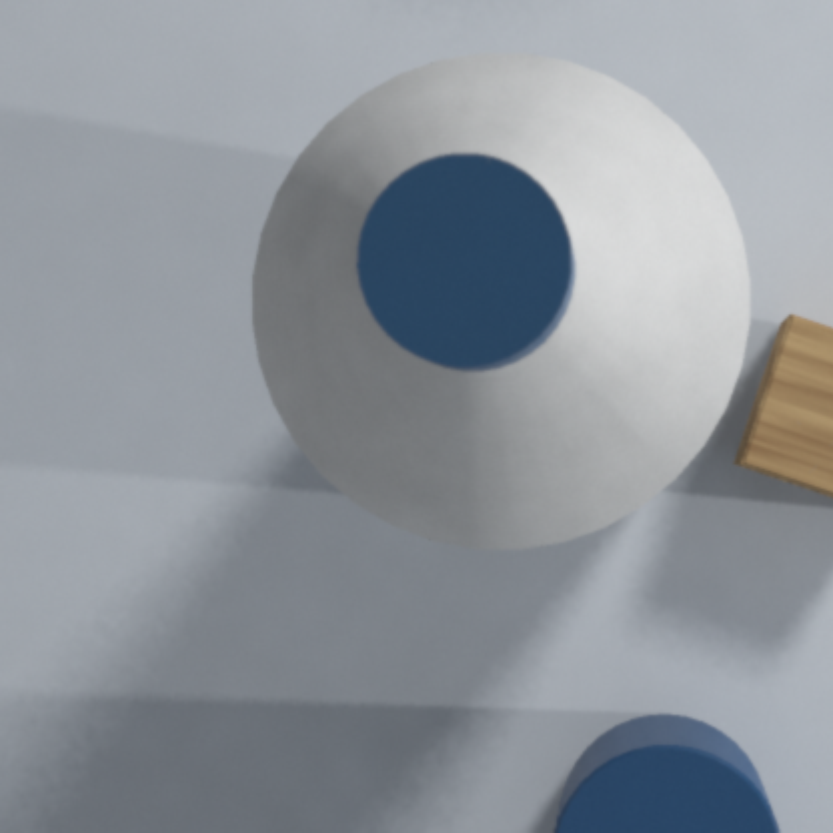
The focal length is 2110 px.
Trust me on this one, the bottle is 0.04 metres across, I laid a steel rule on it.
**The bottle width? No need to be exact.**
0.04 metres

